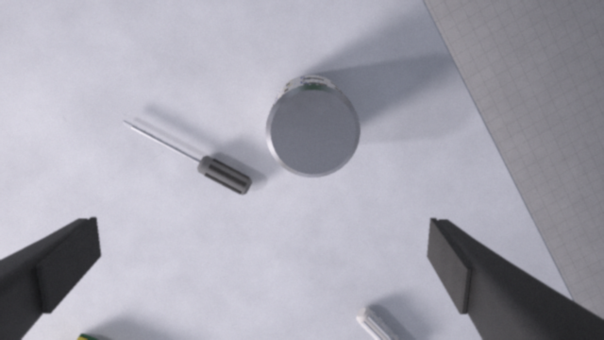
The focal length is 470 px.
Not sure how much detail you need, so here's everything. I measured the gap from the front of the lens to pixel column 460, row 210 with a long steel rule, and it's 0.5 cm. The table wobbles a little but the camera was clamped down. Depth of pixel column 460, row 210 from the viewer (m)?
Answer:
It looks closer to 0.498 m, so I'd double-check that 0.5 cm.
